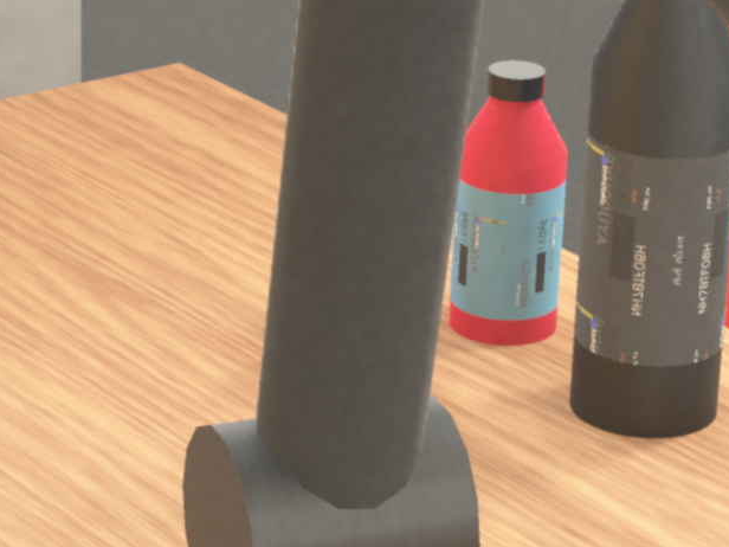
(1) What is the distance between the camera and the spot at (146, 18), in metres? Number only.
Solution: 4.889
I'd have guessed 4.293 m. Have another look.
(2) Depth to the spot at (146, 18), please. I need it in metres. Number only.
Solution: 4.889
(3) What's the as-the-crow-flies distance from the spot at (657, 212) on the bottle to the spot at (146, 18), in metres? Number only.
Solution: 3.424
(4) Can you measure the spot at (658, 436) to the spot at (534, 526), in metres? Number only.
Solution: 0.121
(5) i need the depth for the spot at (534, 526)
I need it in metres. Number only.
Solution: 1.473
